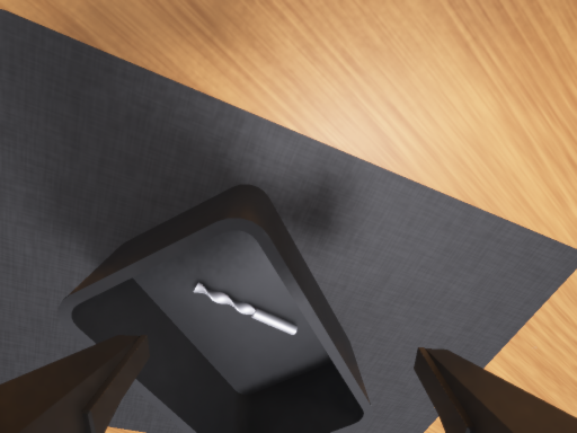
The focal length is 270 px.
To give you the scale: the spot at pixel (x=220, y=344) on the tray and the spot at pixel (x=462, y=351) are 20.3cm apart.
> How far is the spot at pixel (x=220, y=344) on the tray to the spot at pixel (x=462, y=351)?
20.3cm
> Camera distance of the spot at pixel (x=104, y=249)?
16.9cm
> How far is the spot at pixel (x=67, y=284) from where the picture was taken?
17.8cm
